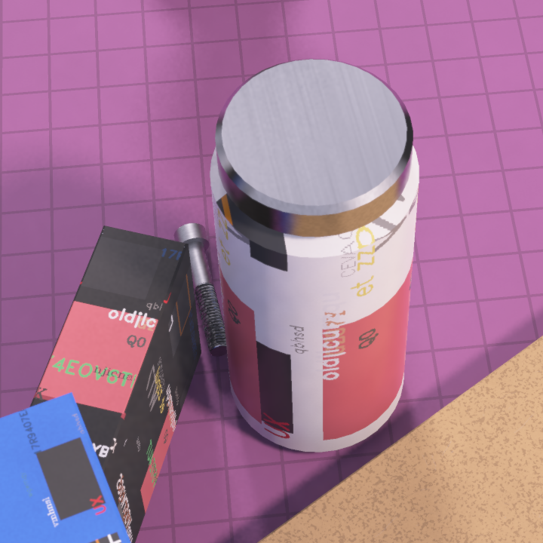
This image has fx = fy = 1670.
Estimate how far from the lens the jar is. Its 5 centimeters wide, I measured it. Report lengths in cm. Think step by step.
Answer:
Physical span = 5.0 cm (from the question)
Edge pixels: (218, 255), (412, 255)
Apparent span = 412 − 218 = 194 px
Depth = focal length × physical span / apparent span = 1670 × 5.0 / 194 = 43.0 cm
